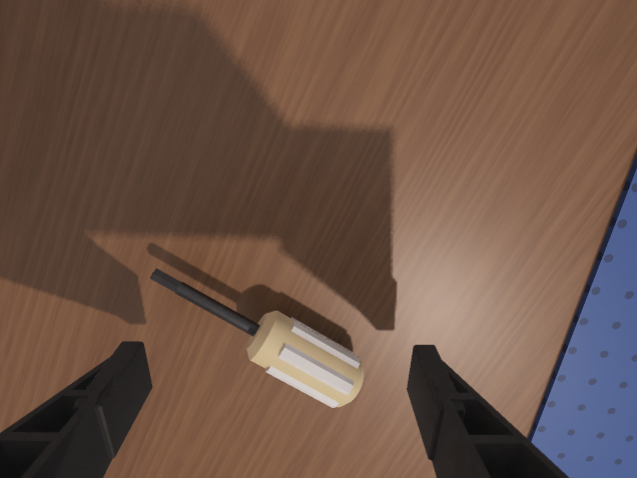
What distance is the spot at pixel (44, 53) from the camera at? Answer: I'd estimate 119 mm.
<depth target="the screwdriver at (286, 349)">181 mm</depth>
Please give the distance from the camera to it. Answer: The camera is 181 mm from the screwdriver at (286, 349).
